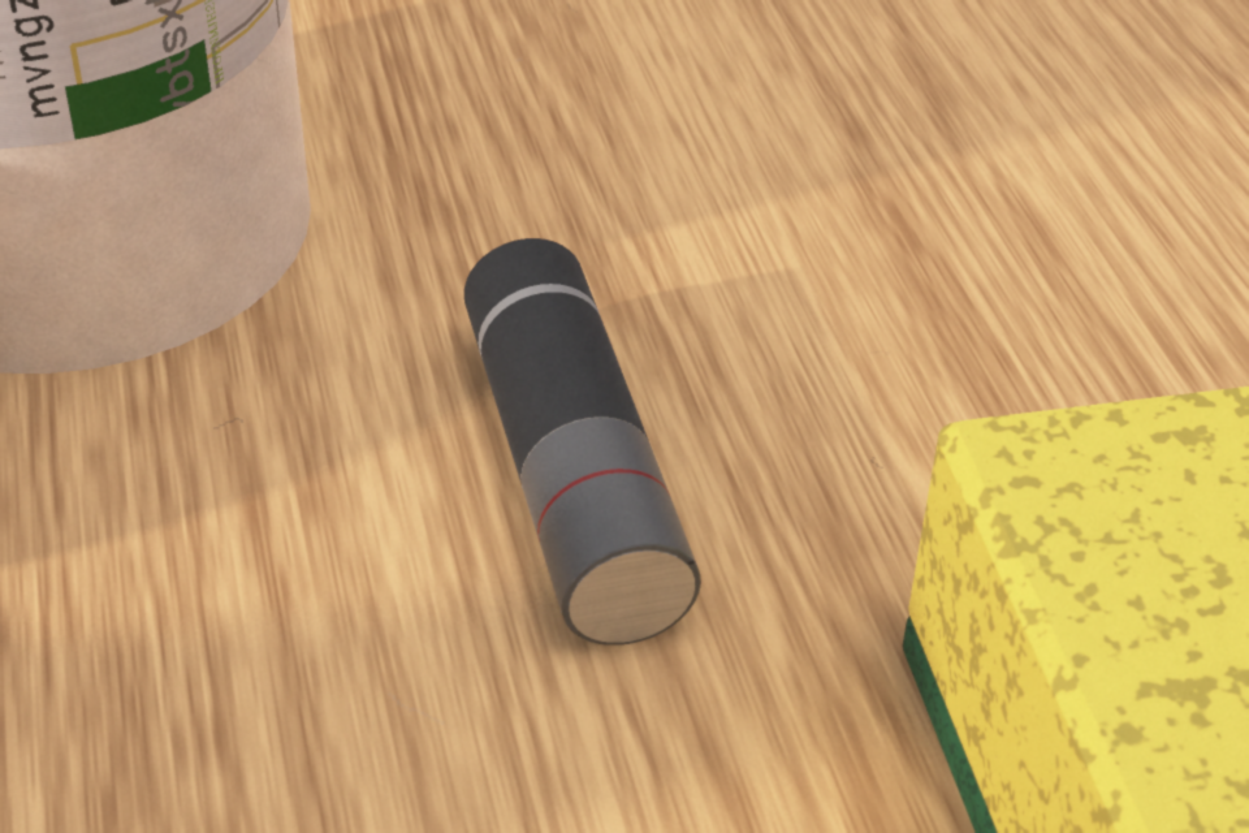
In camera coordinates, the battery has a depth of 26.3 cm.
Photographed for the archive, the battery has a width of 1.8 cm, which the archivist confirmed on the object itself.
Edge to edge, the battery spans 1.8 cm.
